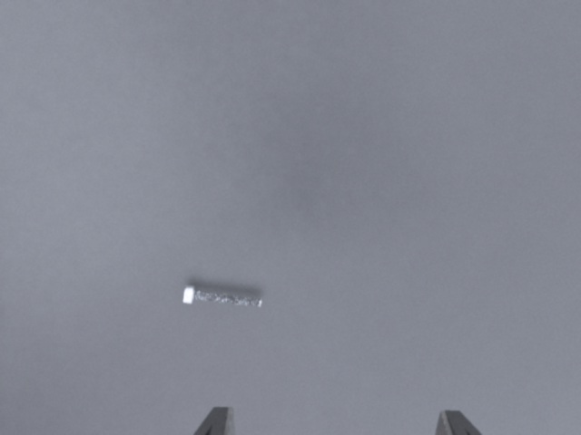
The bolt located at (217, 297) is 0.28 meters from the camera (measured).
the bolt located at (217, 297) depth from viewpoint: 0.28 meters
